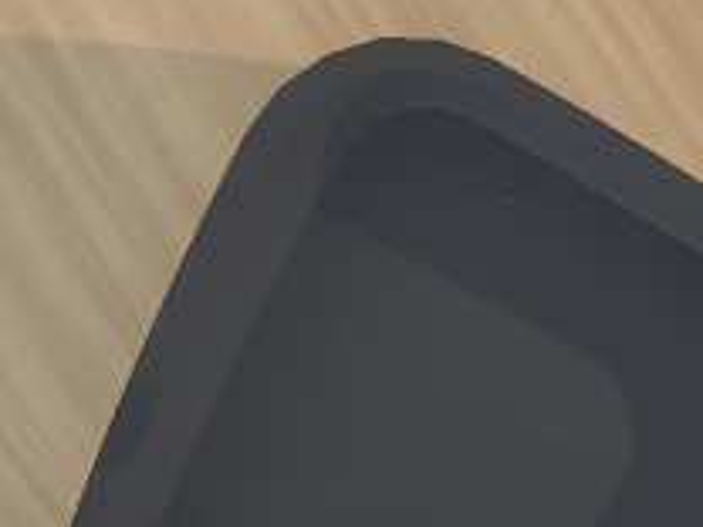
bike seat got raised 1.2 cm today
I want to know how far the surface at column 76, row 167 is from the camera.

21.7 cm

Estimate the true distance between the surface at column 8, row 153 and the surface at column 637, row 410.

18.4 cm

